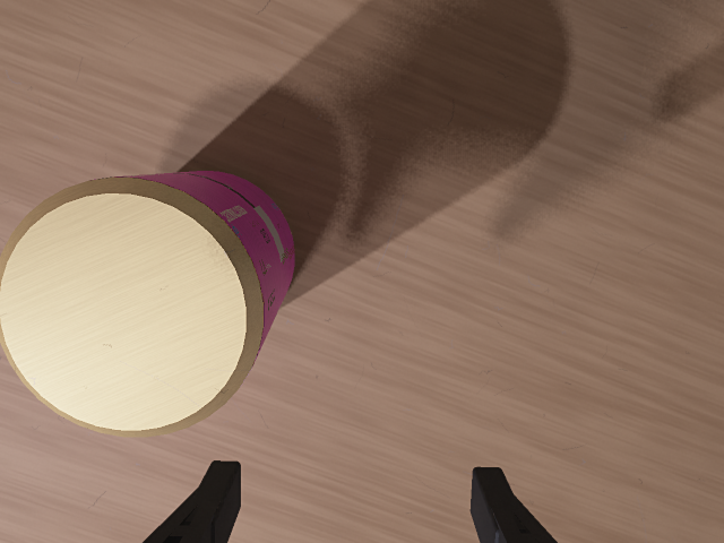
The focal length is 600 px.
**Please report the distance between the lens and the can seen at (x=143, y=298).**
Looks like 16.1 cm.

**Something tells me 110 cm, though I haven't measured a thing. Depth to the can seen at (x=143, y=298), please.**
16.1 cm, roughly.

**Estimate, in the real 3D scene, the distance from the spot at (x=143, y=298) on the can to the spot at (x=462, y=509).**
They're about 20.5 cm apart.

